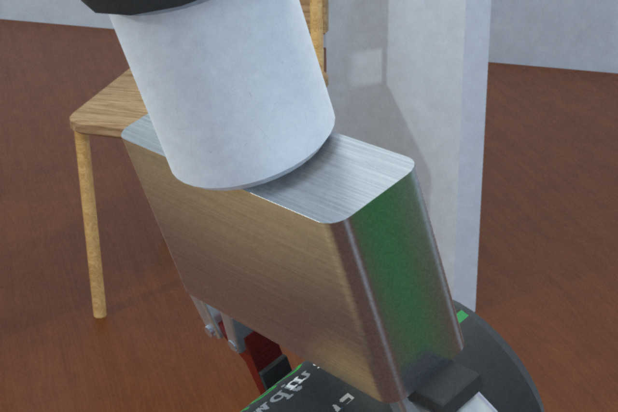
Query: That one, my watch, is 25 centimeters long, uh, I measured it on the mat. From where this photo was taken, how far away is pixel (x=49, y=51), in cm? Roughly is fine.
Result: 426
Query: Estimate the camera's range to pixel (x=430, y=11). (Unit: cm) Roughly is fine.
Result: 253
